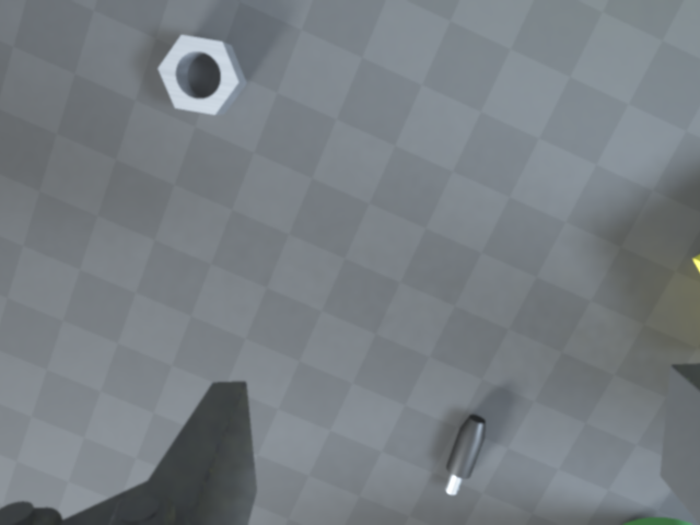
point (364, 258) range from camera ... 251 mm
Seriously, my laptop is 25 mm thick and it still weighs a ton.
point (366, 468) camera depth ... 275 mm
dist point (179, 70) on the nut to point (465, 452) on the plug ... 189 mm
